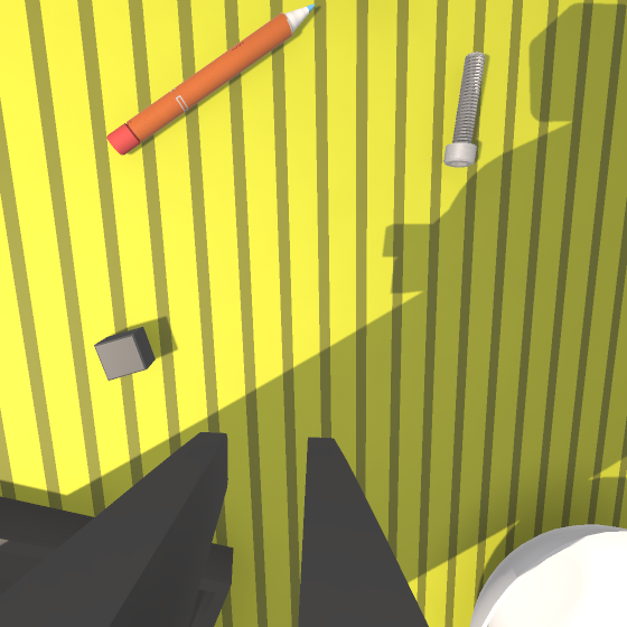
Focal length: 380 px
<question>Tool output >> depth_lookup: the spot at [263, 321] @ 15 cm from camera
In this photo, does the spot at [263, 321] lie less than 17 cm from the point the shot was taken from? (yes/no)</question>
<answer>Yes</answer>
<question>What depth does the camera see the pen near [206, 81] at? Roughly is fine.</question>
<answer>Approx. 13 cm</answer>
